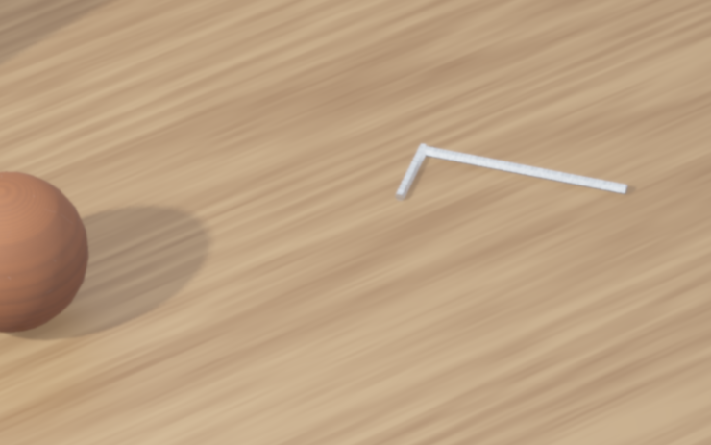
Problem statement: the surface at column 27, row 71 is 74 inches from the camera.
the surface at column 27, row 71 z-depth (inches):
74
